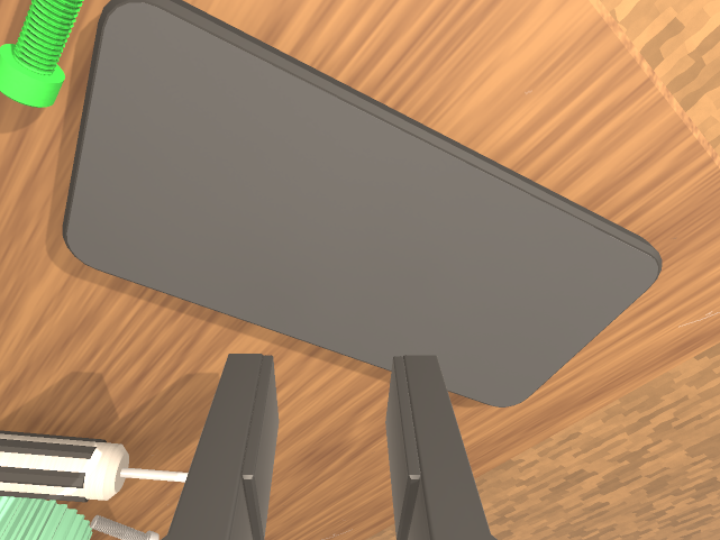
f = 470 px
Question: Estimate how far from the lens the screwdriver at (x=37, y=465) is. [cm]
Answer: 17.3 centimeters.

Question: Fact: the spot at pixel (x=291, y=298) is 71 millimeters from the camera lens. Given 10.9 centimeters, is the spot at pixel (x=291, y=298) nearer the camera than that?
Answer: Yes.

